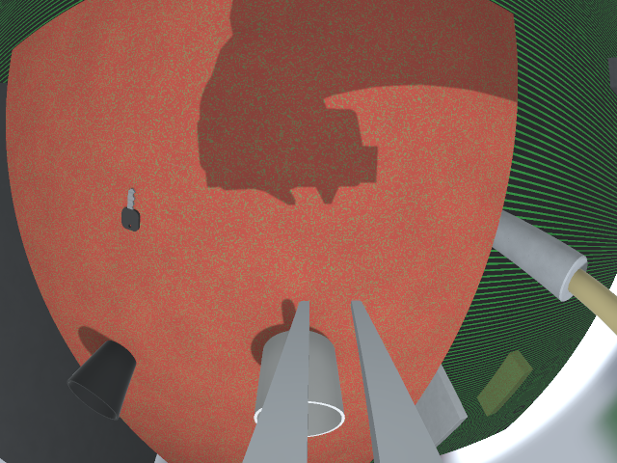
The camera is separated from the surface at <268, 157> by 0.2 m.
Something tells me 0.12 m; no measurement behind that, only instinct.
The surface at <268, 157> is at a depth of 0.2 m.
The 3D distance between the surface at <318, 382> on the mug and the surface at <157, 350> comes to 0.24 m.
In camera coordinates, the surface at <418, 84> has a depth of 0.18 m.
